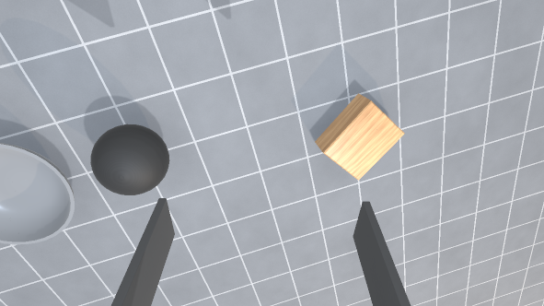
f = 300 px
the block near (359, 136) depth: 10.8 inches
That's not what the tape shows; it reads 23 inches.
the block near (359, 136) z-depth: 23 inches
